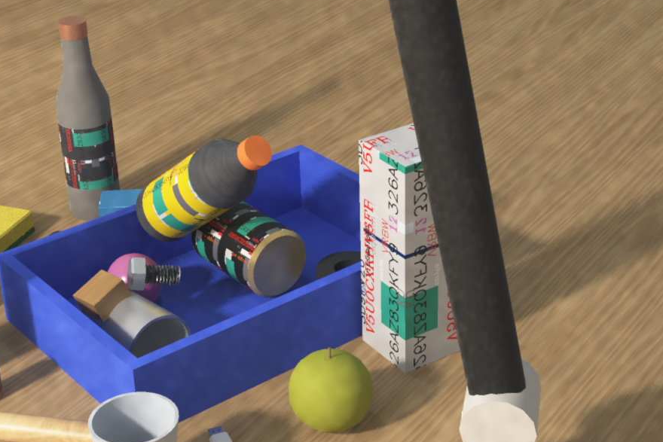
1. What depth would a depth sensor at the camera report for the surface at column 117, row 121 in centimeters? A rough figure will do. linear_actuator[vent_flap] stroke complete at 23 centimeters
It's roughly 175 centimeters from the lens.
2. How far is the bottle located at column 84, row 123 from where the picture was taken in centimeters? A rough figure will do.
Somewhere near 145 centimeters.
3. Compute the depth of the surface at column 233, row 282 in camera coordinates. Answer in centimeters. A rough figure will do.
137 centimeters from the camera.
